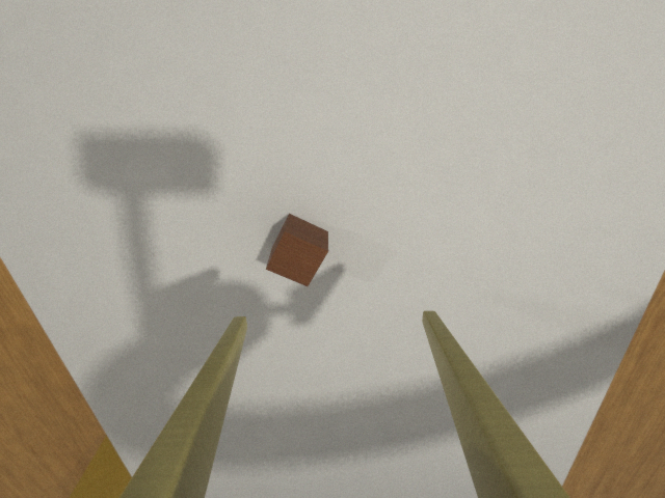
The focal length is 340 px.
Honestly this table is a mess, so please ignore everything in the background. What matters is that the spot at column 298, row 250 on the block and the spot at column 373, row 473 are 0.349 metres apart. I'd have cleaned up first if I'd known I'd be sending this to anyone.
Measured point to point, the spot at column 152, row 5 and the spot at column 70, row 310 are 0.254 metres apart.
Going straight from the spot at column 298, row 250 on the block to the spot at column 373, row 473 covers 0.349 metres.
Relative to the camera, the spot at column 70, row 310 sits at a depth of 0.295 metres.
